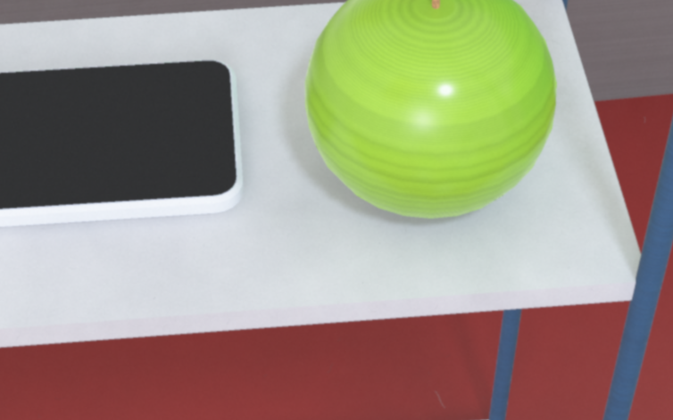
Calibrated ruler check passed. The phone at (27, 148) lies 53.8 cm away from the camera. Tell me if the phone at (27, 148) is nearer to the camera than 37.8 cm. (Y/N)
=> N.
